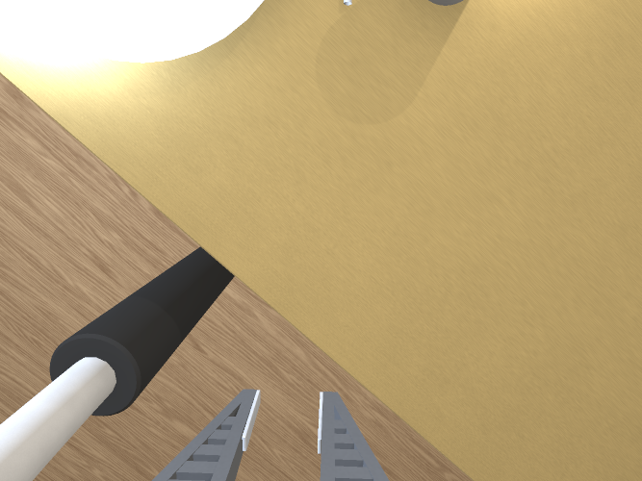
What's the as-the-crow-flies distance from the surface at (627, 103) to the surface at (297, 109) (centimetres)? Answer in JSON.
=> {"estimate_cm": 27.9}
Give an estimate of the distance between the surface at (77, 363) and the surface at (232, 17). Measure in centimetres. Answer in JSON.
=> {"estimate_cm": 33.3}
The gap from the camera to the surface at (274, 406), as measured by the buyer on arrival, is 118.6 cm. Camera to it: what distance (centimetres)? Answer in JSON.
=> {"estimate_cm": 118.6}
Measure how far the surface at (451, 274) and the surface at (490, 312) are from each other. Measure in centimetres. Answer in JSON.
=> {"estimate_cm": 5.4}
